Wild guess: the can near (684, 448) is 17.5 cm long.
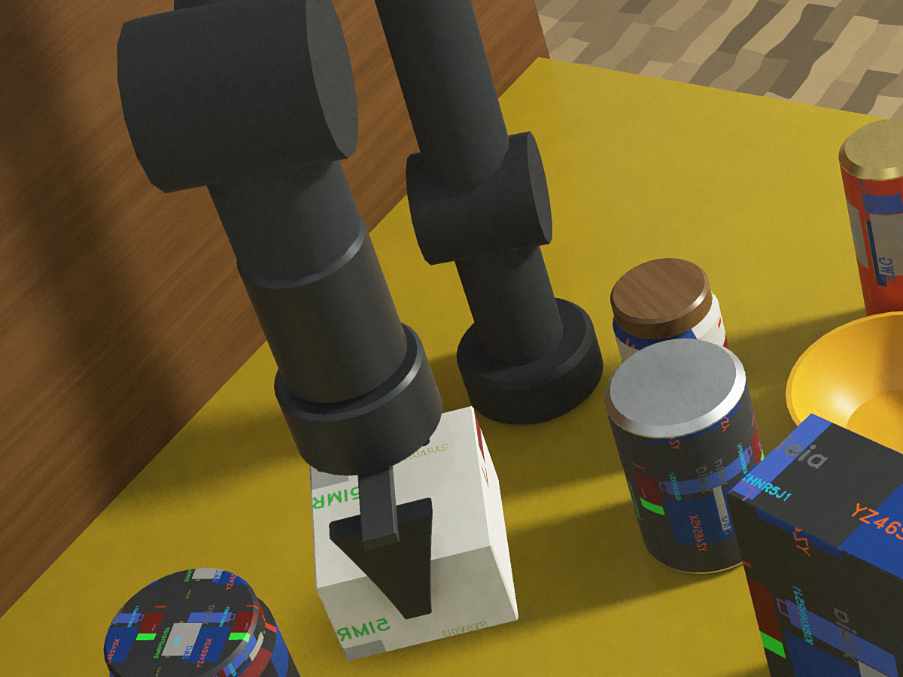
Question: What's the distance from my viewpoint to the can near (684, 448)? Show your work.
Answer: Real size ≈ 12.6 cm
Edges: (663, 342), (720, 570)
Size in the image = √((720 − 663)² + (570 − 342)²) = 235 px
Focal length ≈ 2200 px
Depth = focal length × real size / size in the image = 2200 × 12.6 / 235 = 118.0 cm
